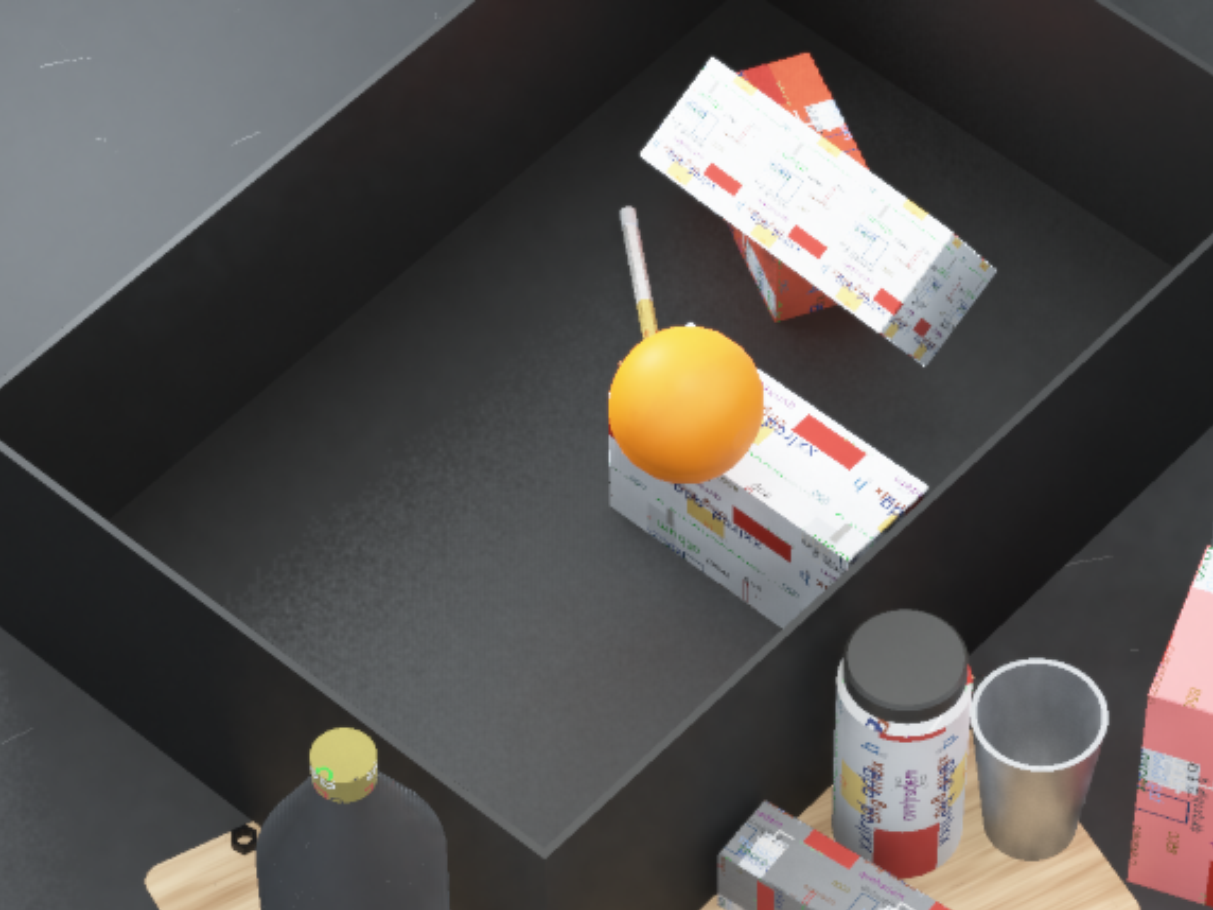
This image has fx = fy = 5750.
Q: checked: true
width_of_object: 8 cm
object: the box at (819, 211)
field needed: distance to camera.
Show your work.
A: Real size ≈ 8.0 cm (your figure)
Edge pixels: (783, 259), (855, 162)
Size in the image = sqrt((855 - 783)^2 + (259 - 162)^2) = 121 px
Depth = focal length * real size / size in the image = 5750 * 8.0 / 121 = 380.2 cm
